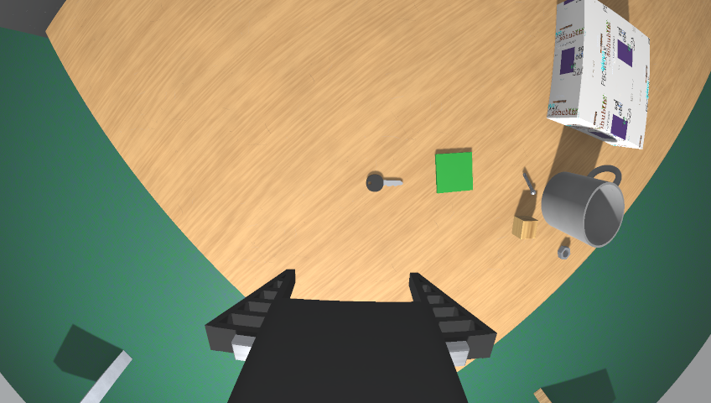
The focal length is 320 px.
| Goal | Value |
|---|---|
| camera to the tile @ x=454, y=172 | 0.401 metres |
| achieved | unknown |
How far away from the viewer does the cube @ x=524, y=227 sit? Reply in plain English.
In camera coordinates, the cube @ x=524, y=227 has a depth of 0.38 metres.

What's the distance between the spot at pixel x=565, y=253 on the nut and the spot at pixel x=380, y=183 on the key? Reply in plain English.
From the spot at pixel x=565, y=253 on the nut to the spot at pixel x=380, y=183 on the key it is 0.324 metres.

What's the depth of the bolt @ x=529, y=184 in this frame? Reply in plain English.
Relative to the camera, the bolt @ x=529, y=184 sits at a depth of 0.389 metres.

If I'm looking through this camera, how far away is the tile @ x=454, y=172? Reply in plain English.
The camera is separated from the tile @ x=454, y=172 by 0.381 metres.

